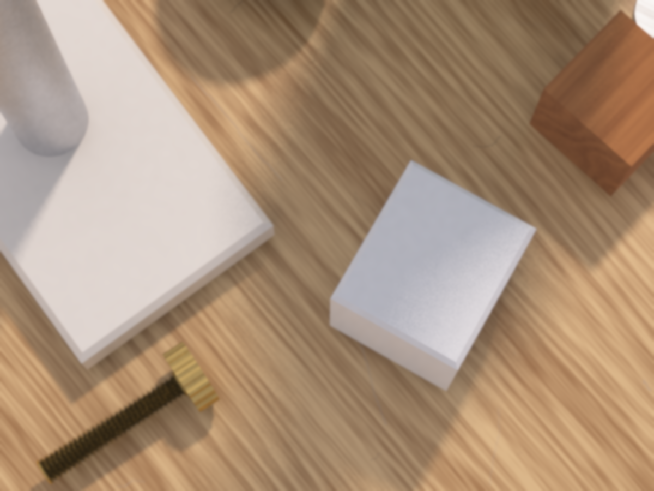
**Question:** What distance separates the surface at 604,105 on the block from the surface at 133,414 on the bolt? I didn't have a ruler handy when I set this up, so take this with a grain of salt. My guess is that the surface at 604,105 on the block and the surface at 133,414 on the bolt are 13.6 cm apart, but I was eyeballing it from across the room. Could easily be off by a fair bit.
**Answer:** Around 15.4 cm, point to point.

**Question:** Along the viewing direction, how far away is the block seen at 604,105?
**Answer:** Depth: 43.3 cm.

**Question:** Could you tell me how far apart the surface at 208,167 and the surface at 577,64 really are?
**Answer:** 10.6 cm

